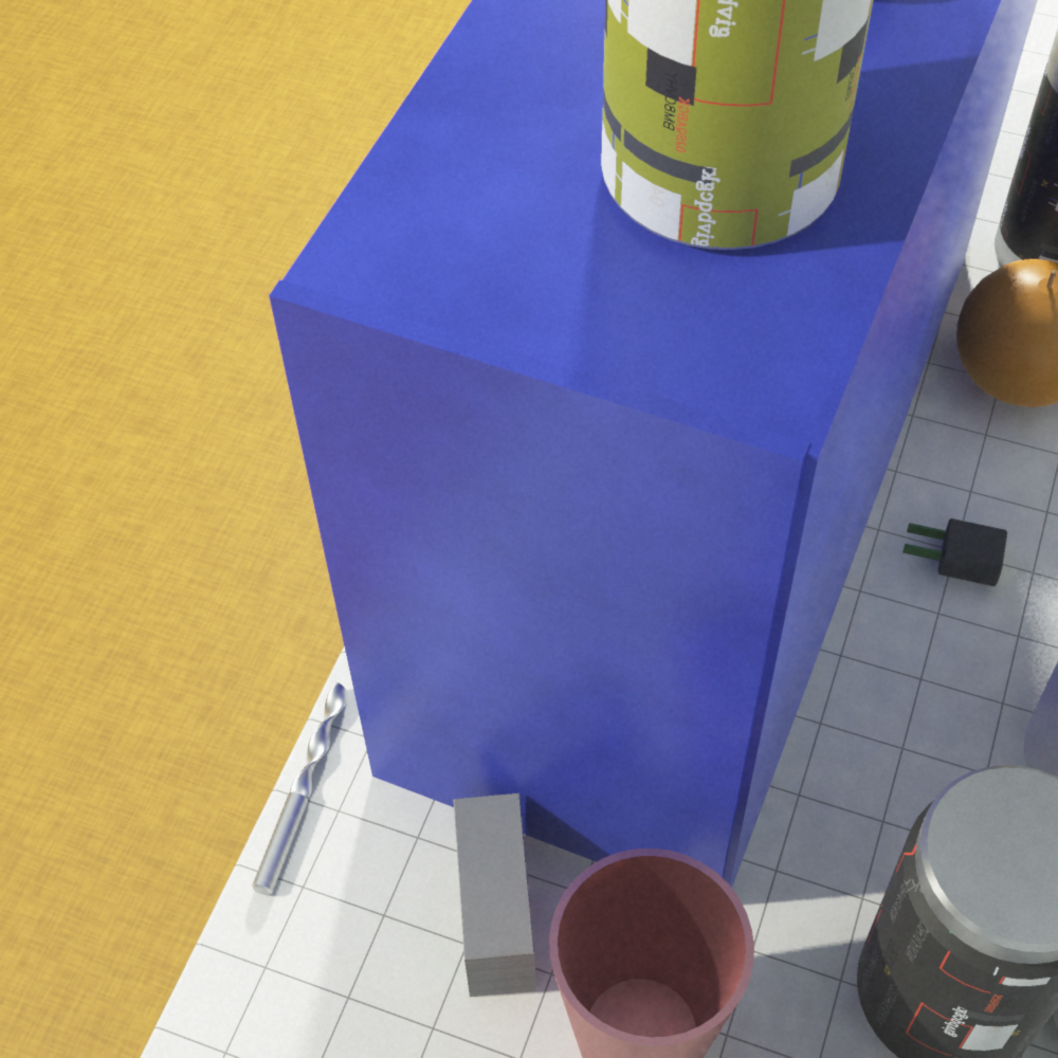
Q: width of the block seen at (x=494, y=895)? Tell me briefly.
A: Something like 0.027 m.
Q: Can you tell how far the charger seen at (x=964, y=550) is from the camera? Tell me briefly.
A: Depth: 0.797 m.
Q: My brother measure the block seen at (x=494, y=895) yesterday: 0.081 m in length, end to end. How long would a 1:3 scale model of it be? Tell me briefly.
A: That would be 0.027 m.
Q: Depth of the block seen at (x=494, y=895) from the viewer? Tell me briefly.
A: 0.677 m from the camera.
